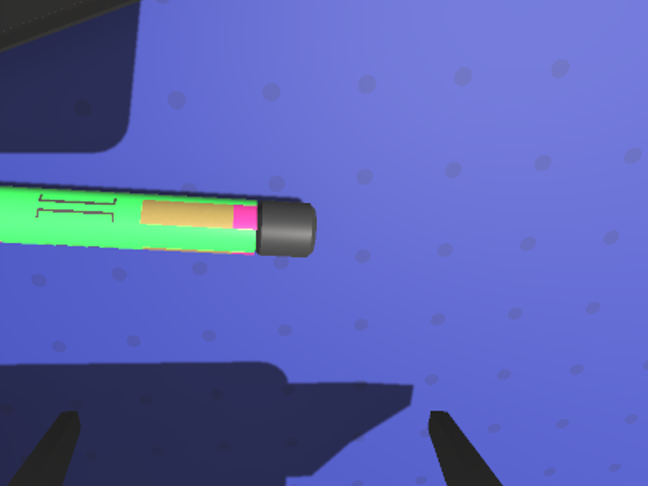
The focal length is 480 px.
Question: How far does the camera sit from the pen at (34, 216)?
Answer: ~7.9cm

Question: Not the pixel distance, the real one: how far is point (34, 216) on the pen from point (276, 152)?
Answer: ~4.6cm

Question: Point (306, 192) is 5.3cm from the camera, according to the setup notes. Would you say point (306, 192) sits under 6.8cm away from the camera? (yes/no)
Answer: yes

